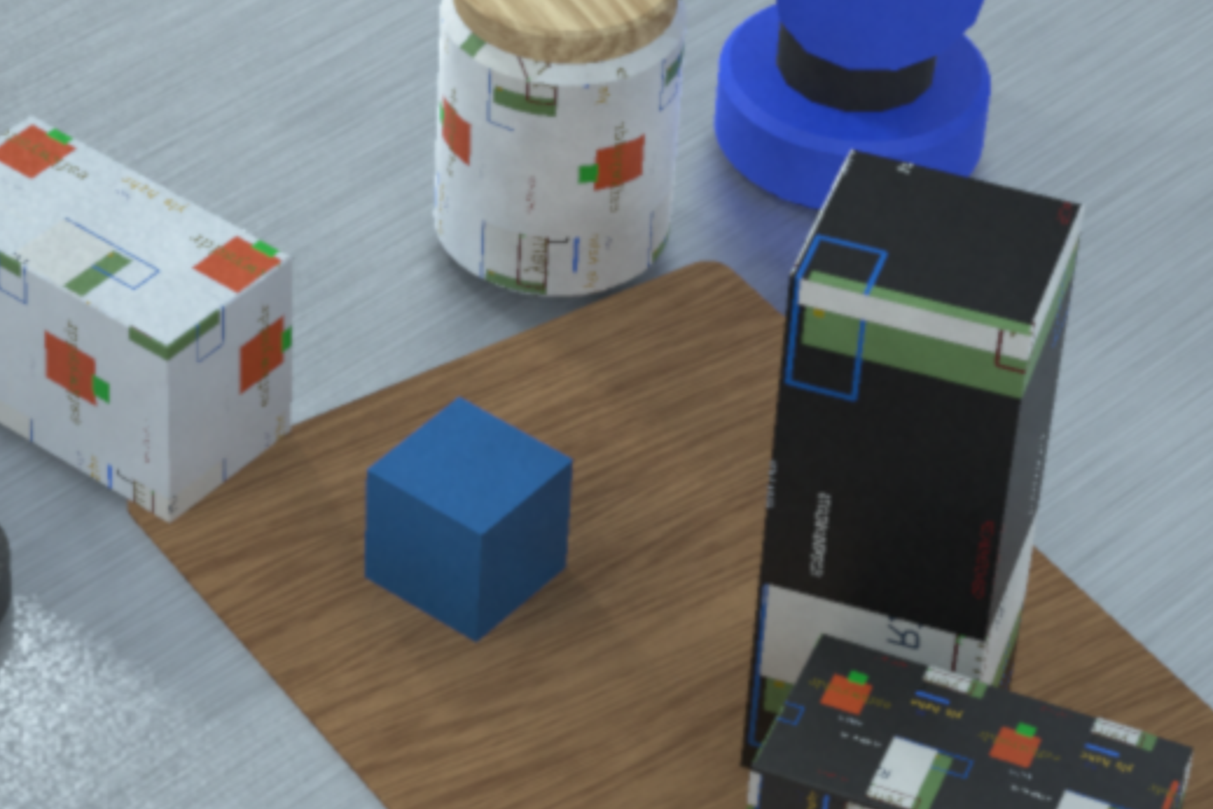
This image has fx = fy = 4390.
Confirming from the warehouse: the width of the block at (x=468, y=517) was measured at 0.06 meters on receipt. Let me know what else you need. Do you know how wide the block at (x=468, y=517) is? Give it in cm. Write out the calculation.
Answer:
Actual span ≈ 6.0 cm (your figure)
No estimate is needed, so the answer is 6.0 cm.
